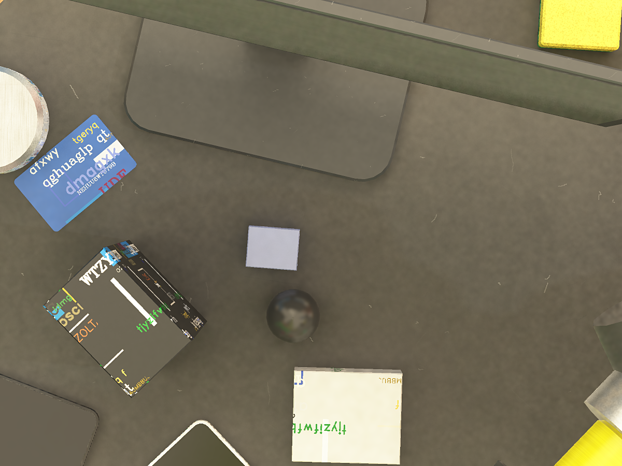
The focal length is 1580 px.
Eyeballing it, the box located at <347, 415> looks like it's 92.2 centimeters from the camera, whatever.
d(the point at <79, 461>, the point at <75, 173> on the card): 23.1 centimeters
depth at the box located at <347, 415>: 125 centimeters
